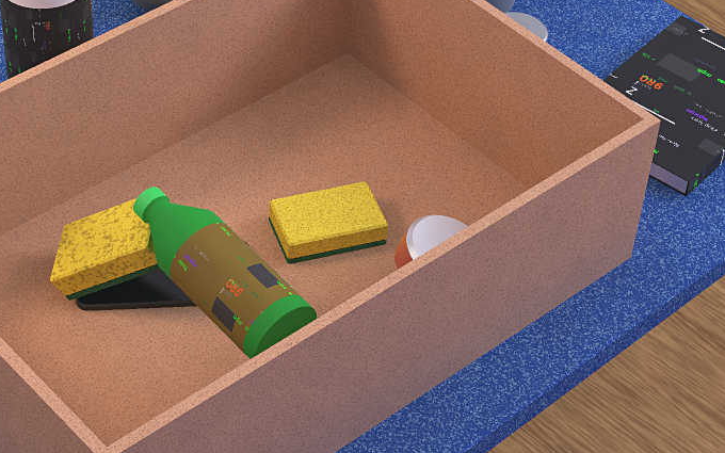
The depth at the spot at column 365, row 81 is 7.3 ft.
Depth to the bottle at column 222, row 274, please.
5.8 ft
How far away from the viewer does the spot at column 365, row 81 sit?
7.3 ft
